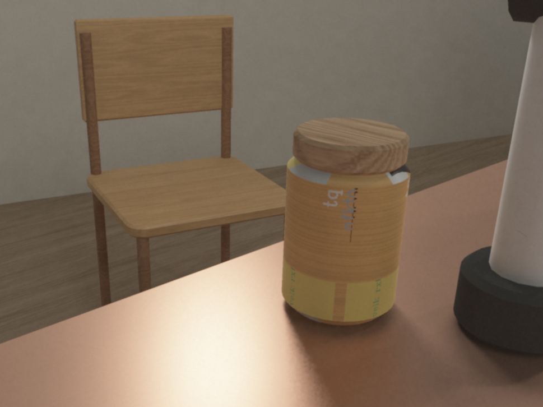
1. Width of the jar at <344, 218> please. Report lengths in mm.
roughly 63 mm
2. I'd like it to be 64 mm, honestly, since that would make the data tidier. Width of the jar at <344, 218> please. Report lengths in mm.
roughly 63 mm
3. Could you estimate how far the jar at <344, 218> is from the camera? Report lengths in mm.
roughly 350 mm
